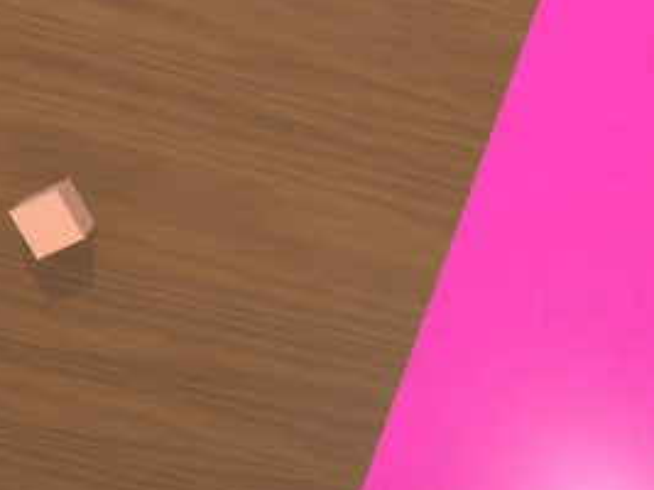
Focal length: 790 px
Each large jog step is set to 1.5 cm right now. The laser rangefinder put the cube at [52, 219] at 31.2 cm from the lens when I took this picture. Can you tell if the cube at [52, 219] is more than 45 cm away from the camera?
no
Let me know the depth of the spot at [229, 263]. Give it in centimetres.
around 34.5 cm
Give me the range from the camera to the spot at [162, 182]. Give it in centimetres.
around 33.3 cm
